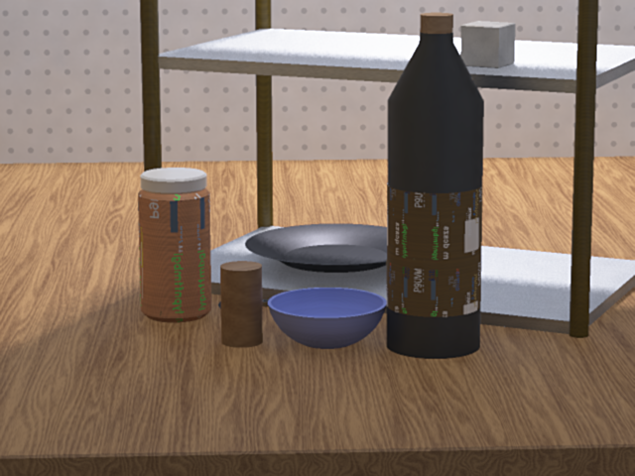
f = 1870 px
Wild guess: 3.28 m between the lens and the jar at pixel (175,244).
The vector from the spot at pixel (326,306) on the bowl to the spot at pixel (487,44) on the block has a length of 0.3 m.
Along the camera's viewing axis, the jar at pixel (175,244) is 1.81 m out.
